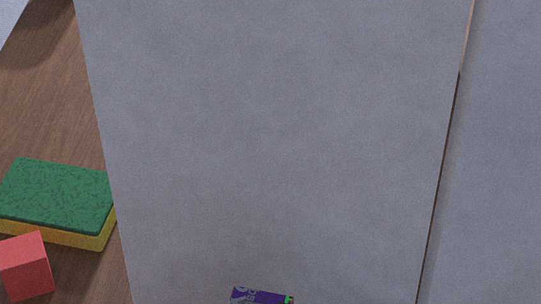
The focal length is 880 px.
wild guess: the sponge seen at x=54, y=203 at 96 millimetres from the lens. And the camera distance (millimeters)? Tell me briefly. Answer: The depth of the sponge seen at x=54, y=203 is 761 millimetres.
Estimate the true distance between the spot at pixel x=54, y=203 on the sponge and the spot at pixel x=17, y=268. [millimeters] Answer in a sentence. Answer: The spot at pixel x=54, y=203 on the sponge and the spot at pixel x=17, y=268 are 82 millimetres apart.
